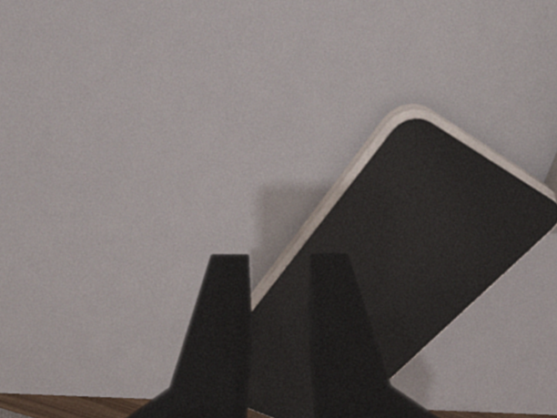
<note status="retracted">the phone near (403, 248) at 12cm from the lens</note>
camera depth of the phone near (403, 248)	16cm.
